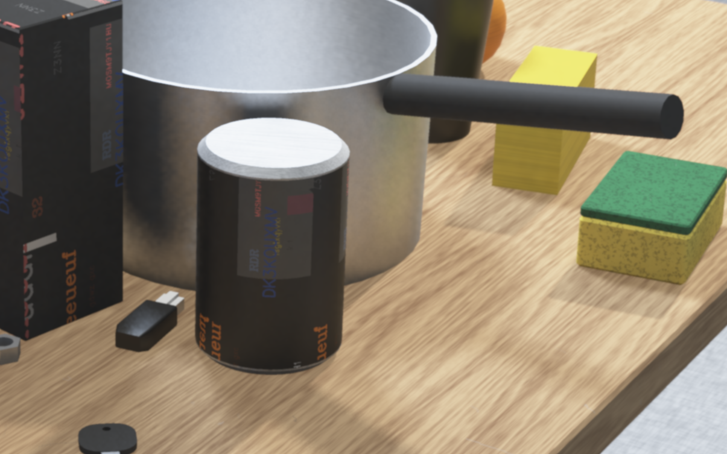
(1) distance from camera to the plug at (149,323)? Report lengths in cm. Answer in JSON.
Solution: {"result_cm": 115.6}
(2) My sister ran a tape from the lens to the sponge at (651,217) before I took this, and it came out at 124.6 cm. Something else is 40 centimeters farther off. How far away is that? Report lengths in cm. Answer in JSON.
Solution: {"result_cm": 164.6}
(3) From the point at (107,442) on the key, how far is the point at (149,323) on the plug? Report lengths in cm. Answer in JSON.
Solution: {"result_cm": 10.9}
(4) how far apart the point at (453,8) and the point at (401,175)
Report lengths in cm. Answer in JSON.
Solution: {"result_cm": 18.6}
